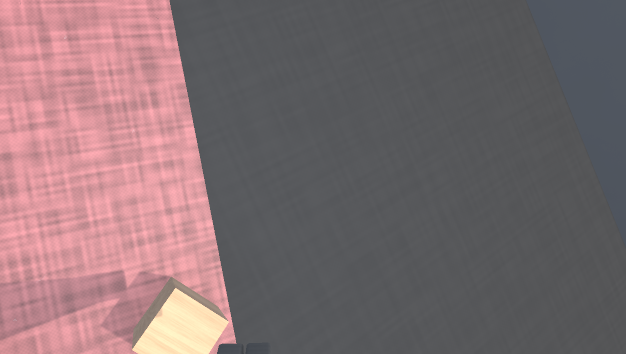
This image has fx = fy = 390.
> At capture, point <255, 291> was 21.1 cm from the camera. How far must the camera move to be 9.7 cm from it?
That comes to 11.4 cm.
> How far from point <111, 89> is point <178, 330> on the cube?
12 cm
